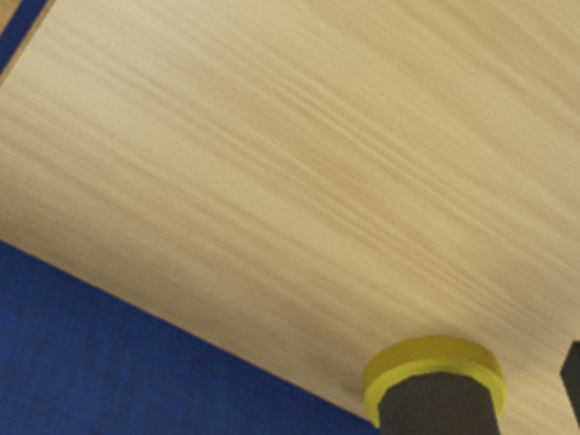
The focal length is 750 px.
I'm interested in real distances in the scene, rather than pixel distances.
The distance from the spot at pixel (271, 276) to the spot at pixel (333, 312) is 4.8 cm.
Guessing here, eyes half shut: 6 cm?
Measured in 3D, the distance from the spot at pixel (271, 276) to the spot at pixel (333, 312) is 4.8 cm.
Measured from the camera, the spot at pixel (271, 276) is 43.5 cm away.
